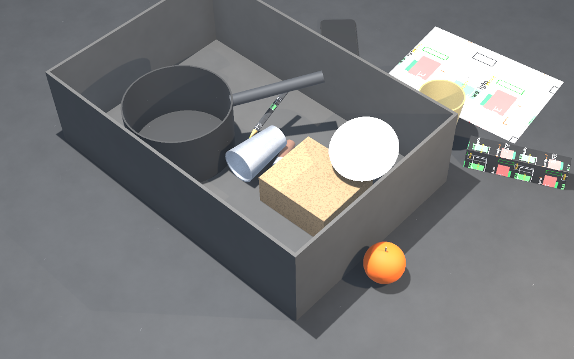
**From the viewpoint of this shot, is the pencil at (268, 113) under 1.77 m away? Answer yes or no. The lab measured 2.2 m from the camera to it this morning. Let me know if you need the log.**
no

